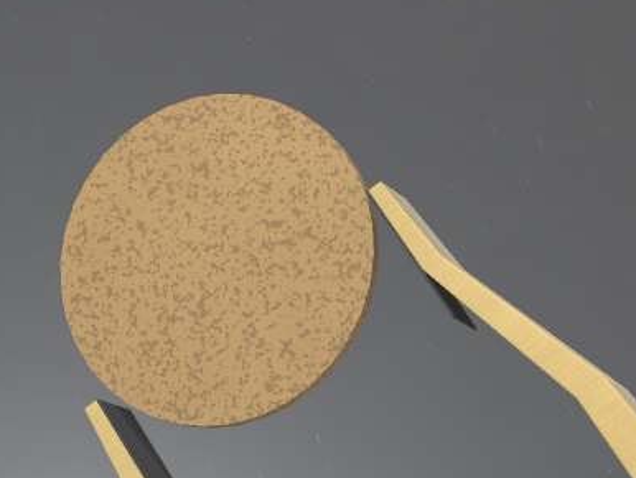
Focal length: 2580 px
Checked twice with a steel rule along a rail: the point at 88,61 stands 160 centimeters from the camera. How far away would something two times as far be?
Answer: 320 centimeters
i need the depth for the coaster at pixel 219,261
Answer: 64.2 centimeters
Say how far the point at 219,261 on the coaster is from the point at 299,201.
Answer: 2.5 centimeters
